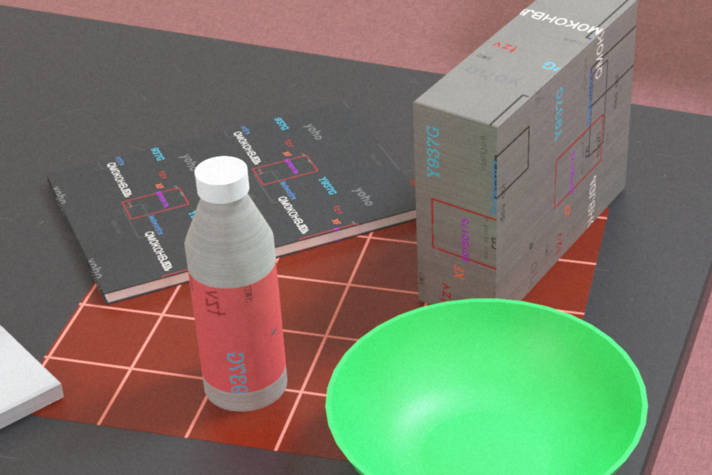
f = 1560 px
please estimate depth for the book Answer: roughly 1163mm
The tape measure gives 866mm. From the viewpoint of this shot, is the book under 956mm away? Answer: yes
